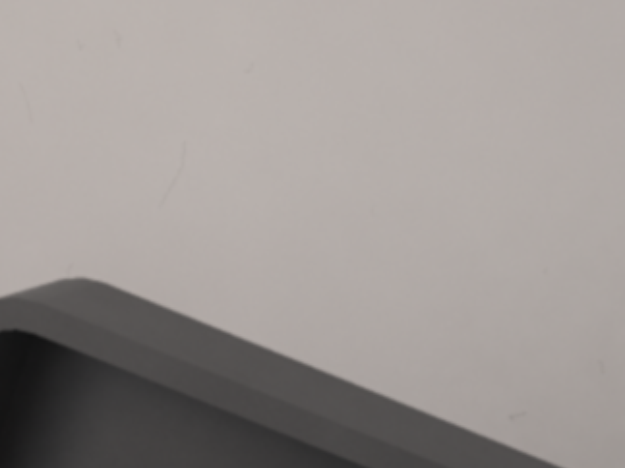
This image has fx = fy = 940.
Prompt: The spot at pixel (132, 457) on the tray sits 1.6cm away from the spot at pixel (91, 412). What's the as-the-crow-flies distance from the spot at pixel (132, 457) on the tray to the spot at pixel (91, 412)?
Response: The stated value is 1.6cm.

